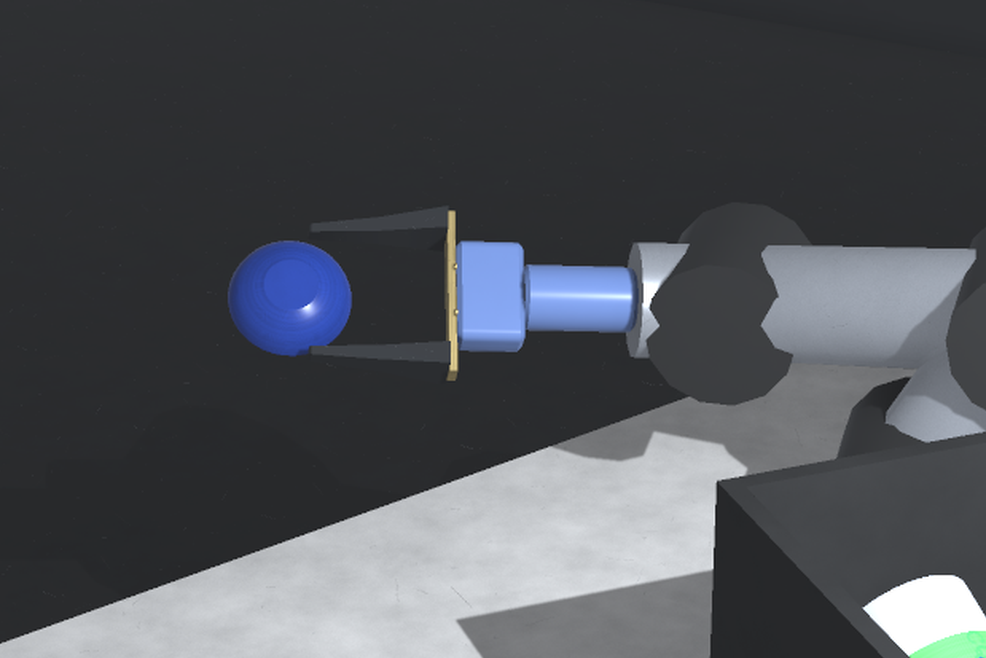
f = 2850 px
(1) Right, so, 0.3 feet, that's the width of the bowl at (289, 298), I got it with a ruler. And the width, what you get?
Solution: 0.3 feet
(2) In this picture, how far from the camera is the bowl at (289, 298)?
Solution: ~7.2 feet
